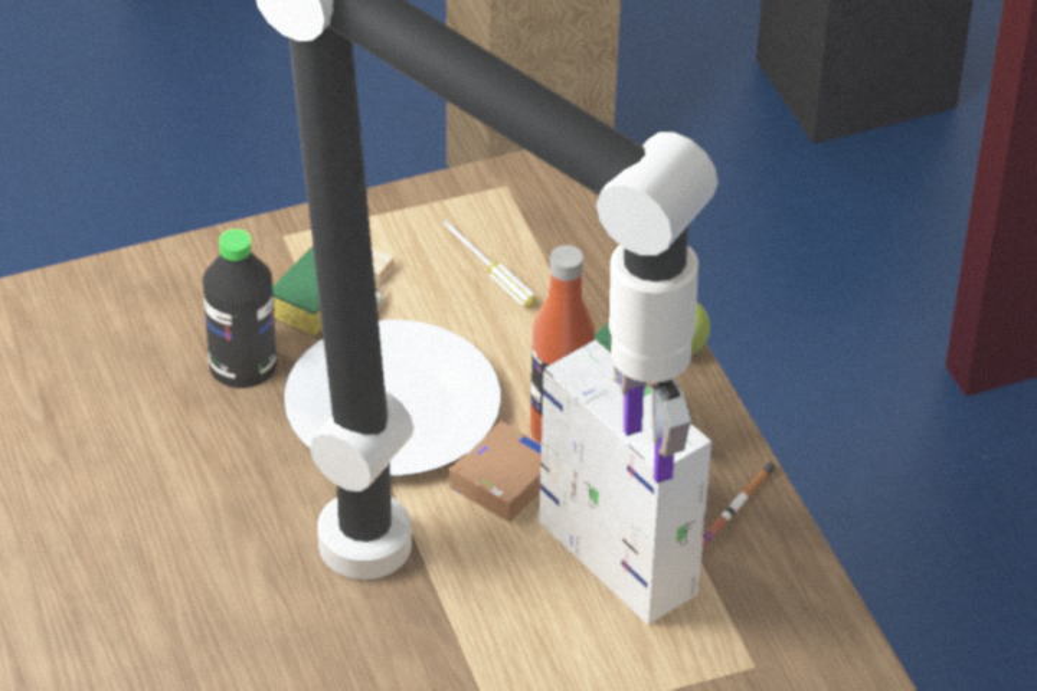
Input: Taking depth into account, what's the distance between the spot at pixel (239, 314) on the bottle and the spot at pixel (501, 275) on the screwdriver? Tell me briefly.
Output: approx 0.31 meters
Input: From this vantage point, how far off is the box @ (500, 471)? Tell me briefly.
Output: Roughly 2.98 meters from the viewpoint.
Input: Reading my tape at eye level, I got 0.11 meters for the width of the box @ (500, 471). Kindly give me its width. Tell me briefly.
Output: From what you told me, 0.11 meters.
